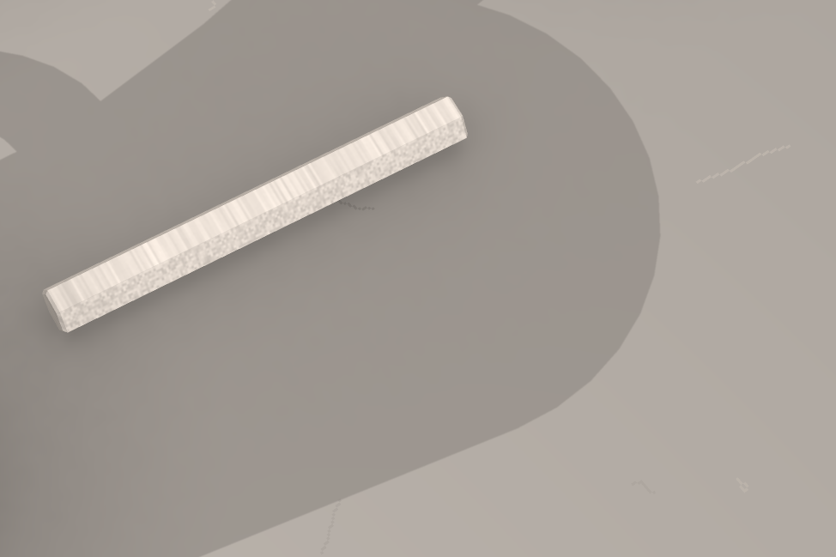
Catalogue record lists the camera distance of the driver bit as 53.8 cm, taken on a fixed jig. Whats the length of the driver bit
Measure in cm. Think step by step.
Distance from the camera ≈ 53.8 cm (your figure)
Edge pixels: (50, 313), (461, 114)
Size in the image = √((461 − 50)² + (313 − 114)²) = 457 px
Focal length ≈ 3150 px
Physical size = distance from the camera × size in the image ÷ focal length = 53.8 × 457 ÷ 3150 = 7.8 cm
